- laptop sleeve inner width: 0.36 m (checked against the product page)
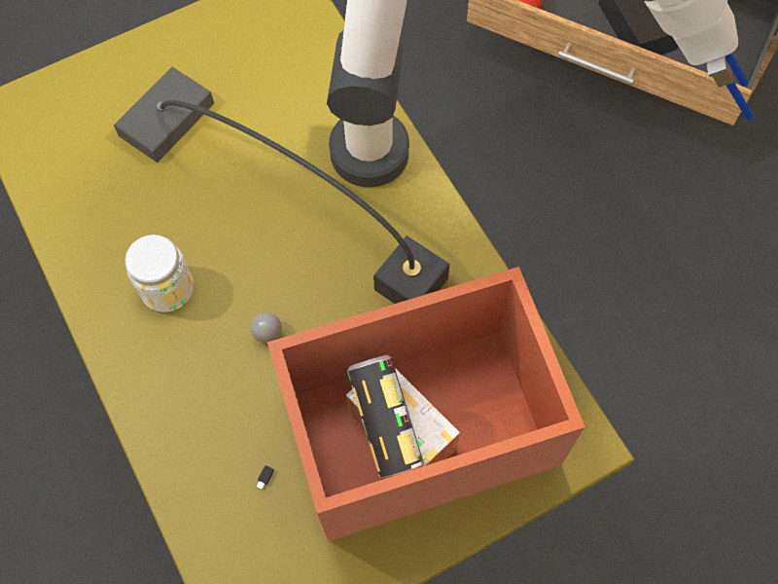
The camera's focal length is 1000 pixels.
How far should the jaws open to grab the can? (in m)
around 0.052 m
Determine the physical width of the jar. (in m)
around 0.071 m
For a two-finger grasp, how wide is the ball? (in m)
around 0.038 m
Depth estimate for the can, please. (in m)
around 1.116 m
